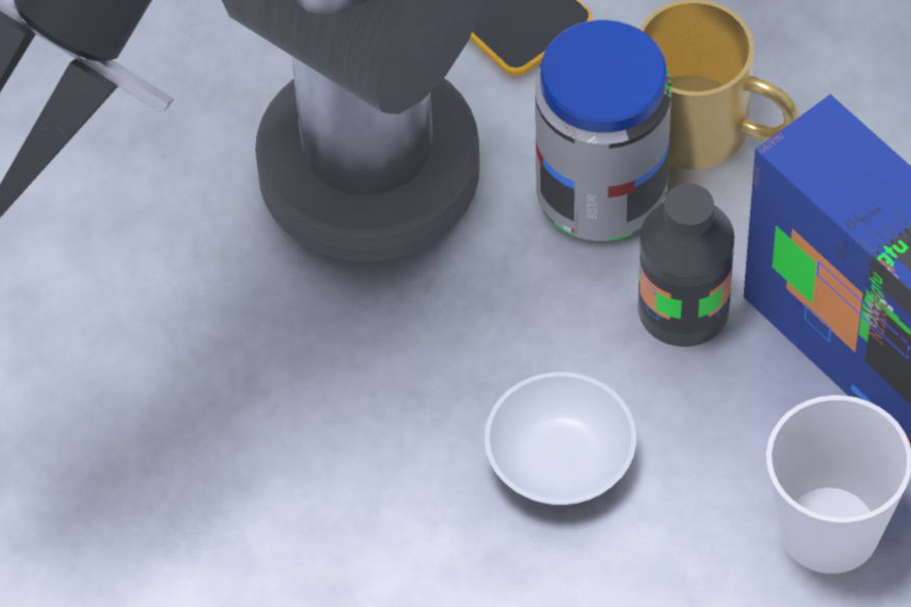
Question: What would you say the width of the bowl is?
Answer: 0.09 m

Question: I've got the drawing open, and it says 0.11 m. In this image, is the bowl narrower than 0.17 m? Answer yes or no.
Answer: yes

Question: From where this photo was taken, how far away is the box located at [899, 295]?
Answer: 2.53 m

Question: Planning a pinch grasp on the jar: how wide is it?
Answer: 0.1 m

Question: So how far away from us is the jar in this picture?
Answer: 2.64 m

